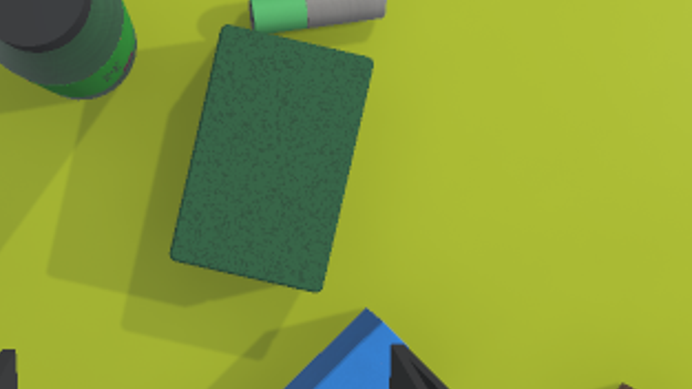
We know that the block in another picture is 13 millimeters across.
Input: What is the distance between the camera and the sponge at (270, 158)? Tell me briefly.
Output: Approximately 288 millimeters.
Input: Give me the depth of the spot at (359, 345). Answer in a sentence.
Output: I'd estimate 302 millimeters.
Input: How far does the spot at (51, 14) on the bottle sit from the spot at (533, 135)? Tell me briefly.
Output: Looks like 202 millimeters.
